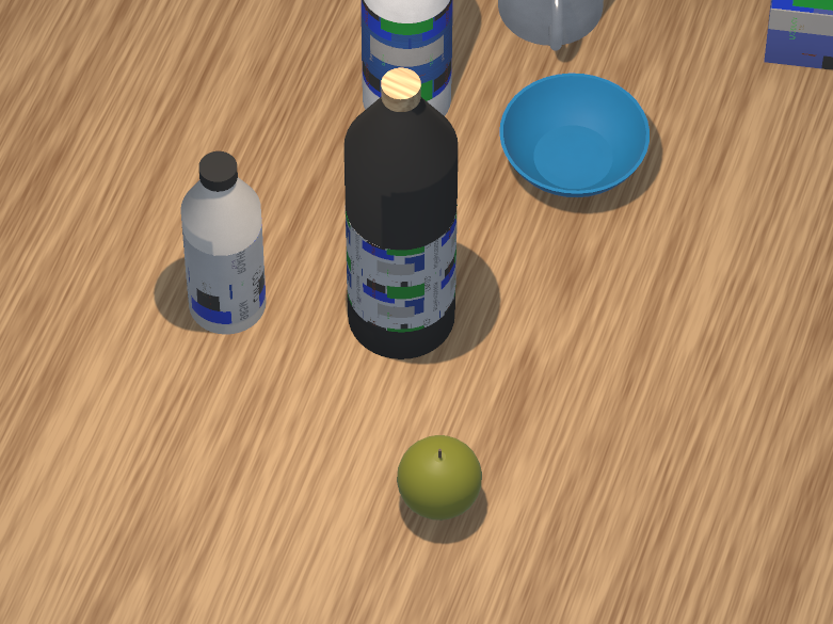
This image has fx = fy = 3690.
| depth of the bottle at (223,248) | 2.91 metres. |
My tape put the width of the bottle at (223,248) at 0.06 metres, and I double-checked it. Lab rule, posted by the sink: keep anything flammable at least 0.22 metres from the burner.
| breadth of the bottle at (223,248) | 0.06 metres. |
